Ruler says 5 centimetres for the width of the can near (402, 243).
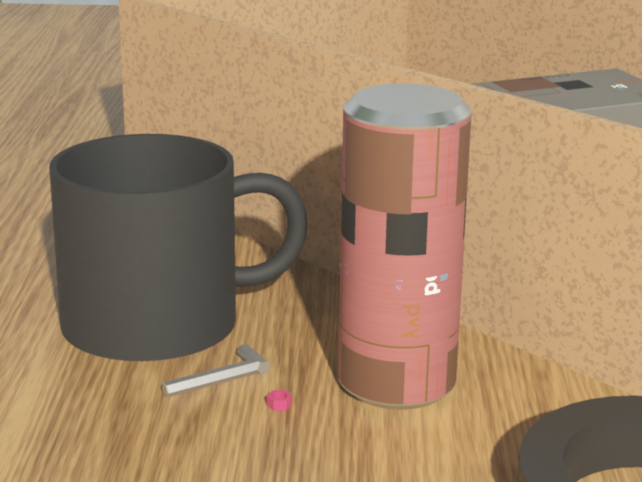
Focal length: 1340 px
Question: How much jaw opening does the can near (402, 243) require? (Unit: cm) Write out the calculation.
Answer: Actual size = 5.0 cm (from the question)
So the width is 5.0 cm.
